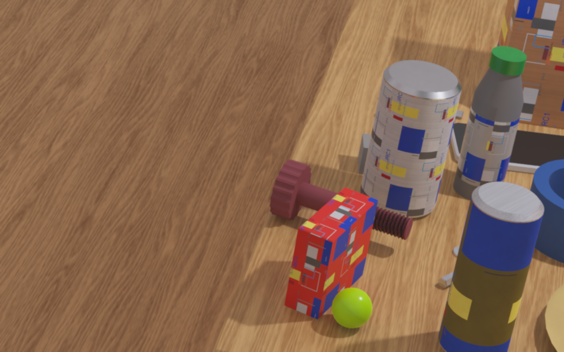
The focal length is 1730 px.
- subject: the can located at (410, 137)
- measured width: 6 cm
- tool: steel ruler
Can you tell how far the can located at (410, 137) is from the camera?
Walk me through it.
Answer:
True size ≈ 6.0 cm (given)
Endpoints: (372, 129), (448, 146)
Size in pixels = √((448 − 372)² + (146 − 129)²) = 78 px
Distance from the camera = focal length × true size / size in pixels = 1730 × 6.0 / 78 = 133.1 cm
